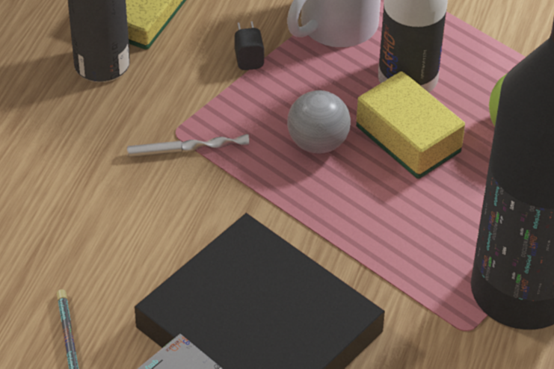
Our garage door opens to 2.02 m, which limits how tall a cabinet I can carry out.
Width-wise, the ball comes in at 0.06 m.
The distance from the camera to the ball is 1.48 m.
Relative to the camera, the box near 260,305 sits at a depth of 1.36 m.
